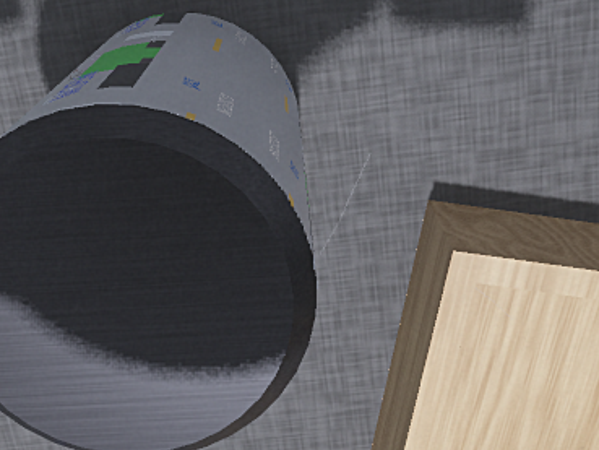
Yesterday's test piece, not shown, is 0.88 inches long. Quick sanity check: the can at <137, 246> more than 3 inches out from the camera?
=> yes
